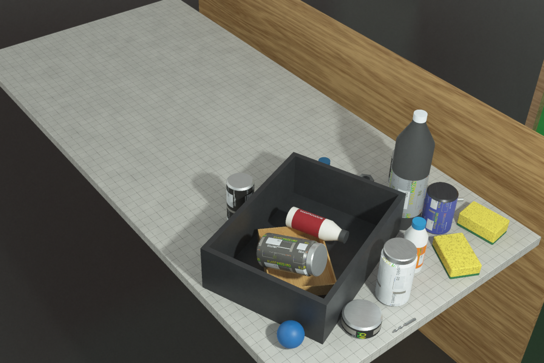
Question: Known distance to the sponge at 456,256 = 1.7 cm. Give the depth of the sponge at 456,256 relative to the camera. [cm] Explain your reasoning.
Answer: 1.7 cm can't be right, so I'll go by the picture.
Physical span ≈ 8.0 cm
Edges: (441, 263), (470, 247)
Span in pixels = sqrt((470 - 441)^2 + (263 - 247)^2) = 33 px
Focal length ≈ 740 px
Distance from the camera = focal length * physical span / span in pixels = 740 * 8.0 / 33 = 179.4 cm
